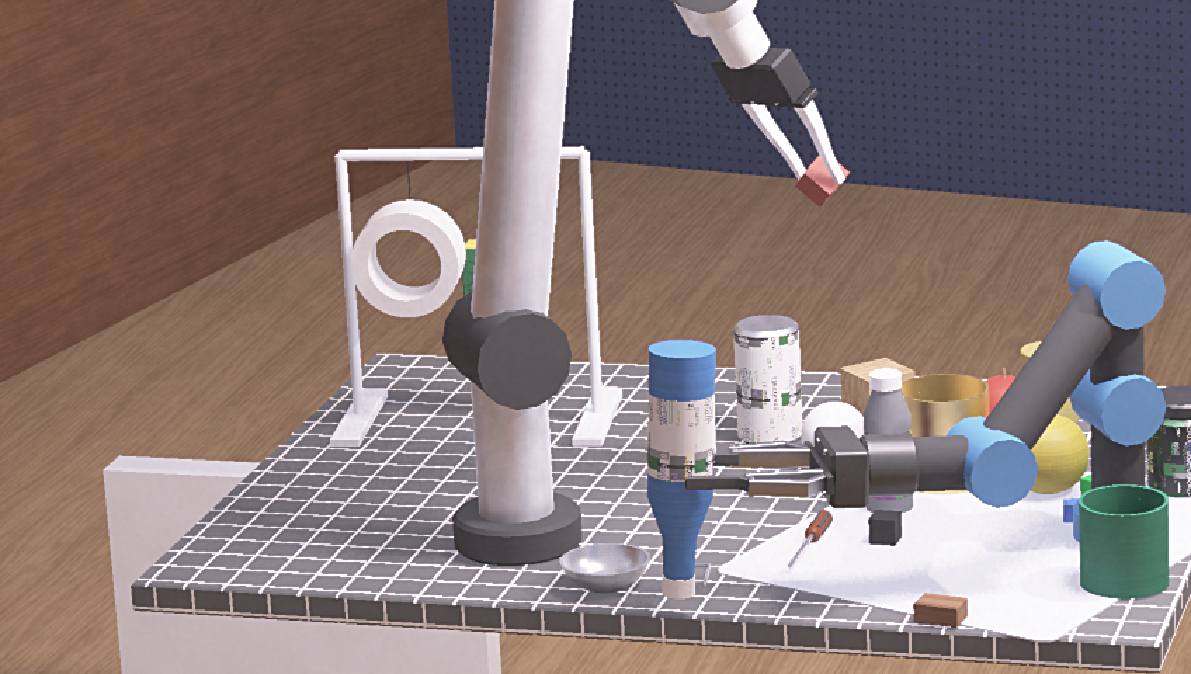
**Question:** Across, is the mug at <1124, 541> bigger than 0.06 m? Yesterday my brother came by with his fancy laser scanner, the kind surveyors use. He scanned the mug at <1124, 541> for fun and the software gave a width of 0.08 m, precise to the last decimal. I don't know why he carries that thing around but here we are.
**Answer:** yes

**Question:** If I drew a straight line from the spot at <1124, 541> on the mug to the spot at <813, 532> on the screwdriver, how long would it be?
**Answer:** approximately 0.33 m

